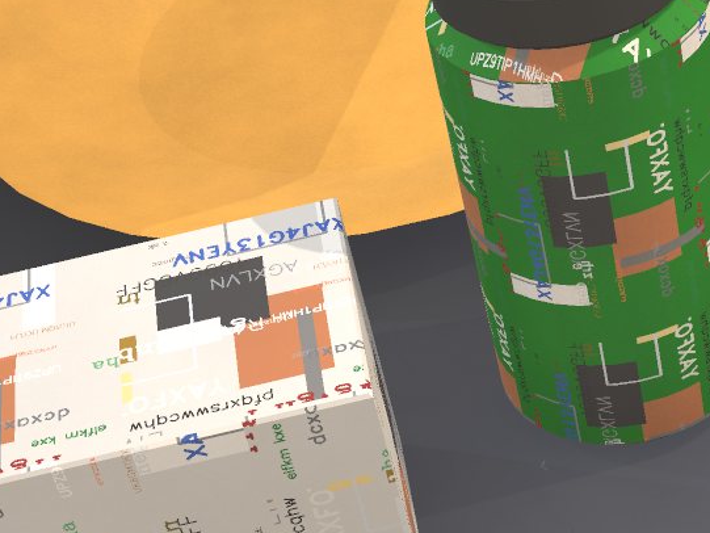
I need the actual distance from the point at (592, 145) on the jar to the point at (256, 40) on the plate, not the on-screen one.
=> 24.2 centimeters
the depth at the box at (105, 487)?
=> 43.8 centimeters
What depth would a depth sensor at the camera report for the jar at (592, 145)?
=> 45.4 centimeters
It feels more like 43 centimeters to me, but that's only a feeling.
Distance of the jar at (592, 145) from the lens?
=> 45.4 centimeters
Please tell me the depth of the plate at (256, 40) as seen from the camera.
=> 67.8 centimeters
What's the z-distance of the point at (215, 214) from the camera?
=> 59.1 centimeters
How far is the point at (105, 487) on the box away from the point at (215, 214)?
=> 16.4 centimeters
